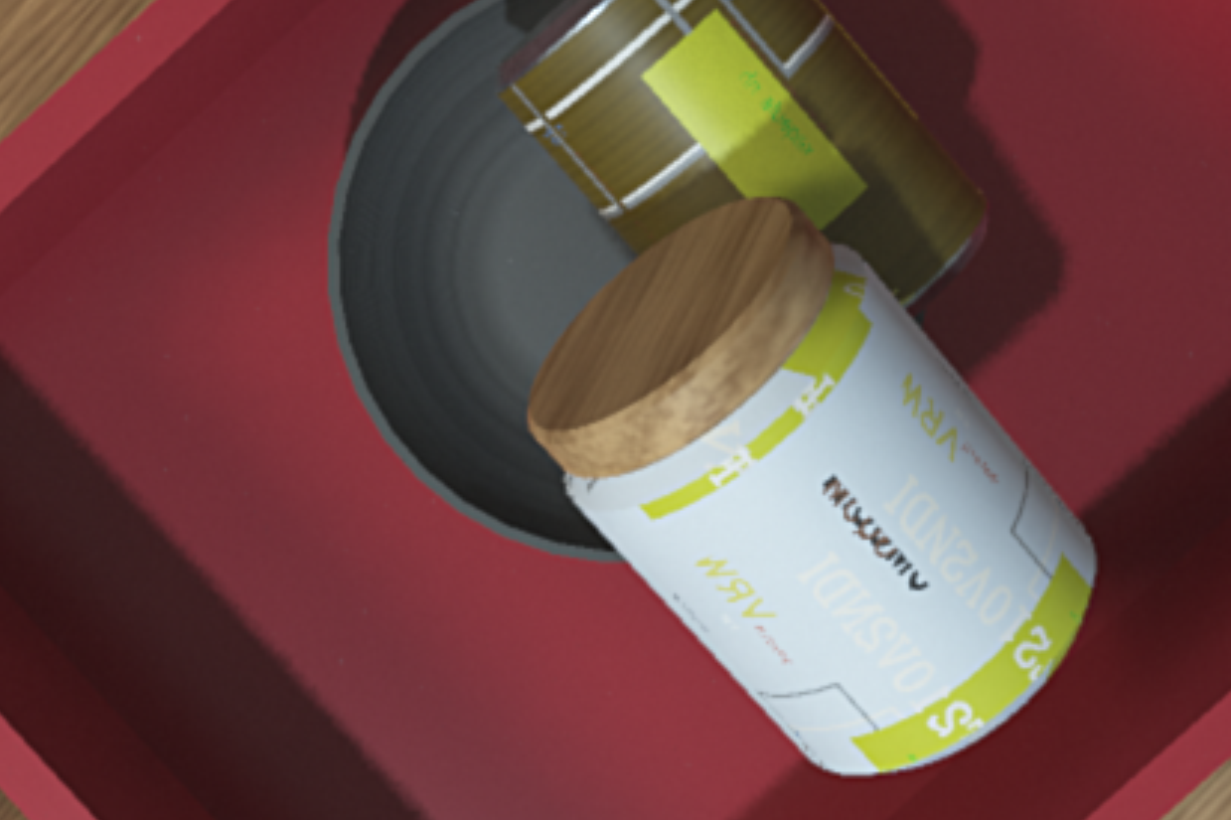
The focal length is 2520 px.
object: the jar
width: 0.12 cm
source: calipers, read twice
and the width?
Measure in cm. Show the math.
0.12 cm can't be right, so I'll go by the picture.
Depth: about 56.0 cm
Edges: (676, 609), (955, 376)
Size in pixels = sqrt((955 - 676)^2 + (609 - 376)^2) = 363 px
Actual size = depth * size in pixels / focal length = 56.0 * 363 / 2520 = 8.1 cm
